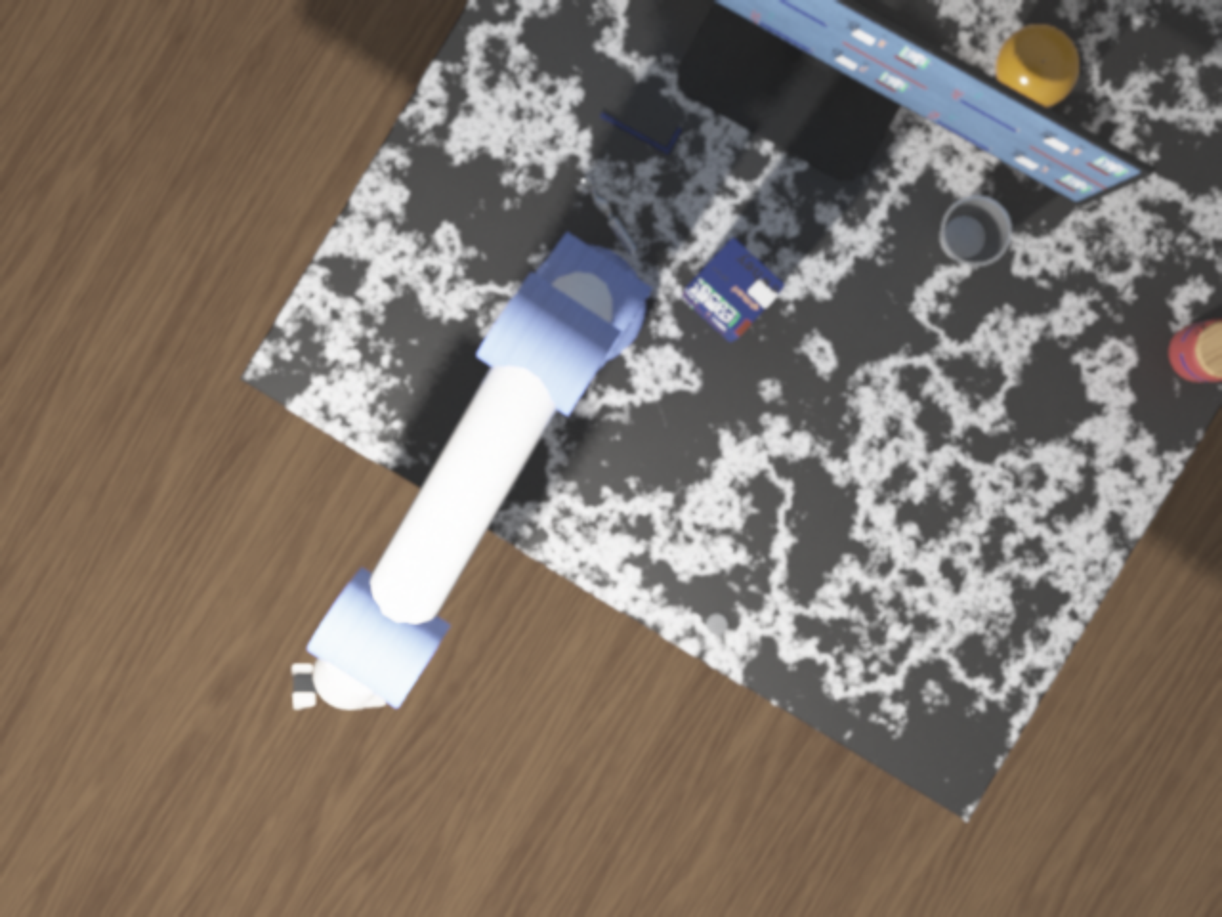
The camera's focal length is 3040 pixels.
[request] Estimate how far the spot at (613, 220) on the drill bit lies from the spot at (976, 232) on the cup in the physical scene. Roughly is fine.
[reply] Somewhere around 37cm.
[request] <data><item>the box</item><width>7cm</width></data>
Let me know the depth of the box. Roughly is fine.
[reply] The camera is 293cm from the box.
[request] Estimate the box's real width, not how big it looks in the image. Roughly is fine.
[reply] 7cm wide.
